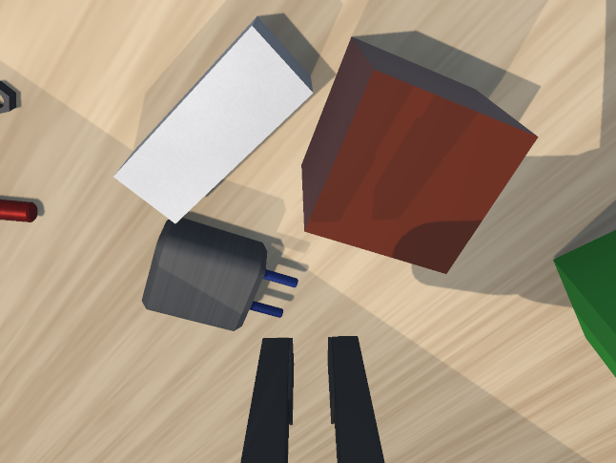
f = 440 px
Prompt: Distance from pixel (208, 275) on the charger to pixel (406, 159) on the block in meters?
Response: 0.094

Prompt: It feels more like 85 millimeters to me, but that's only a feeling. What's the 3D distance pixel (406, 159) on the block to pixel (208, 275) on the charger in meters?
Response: 0.094

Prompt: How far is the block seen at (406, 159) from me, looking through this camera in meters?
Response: 0.124

